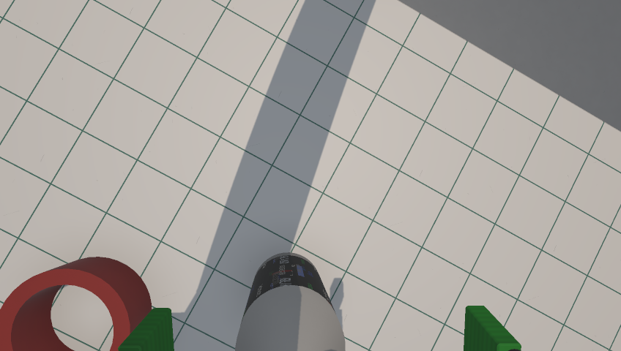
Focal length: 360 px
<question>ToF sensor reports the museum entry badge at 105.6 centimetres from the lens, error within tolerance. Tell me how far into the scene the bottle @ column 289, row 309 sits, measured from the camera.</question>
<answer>19.9 centimetres</answer>
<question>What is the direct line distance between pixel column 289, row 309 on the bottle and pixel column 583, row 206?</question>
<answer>34.1 centimetres</answer>
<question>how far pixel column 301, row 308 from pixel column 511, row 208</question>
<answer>26.7 centimetres</answer>
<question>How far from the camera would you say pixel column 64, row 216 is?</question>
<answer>32.7 centimetres</answer>
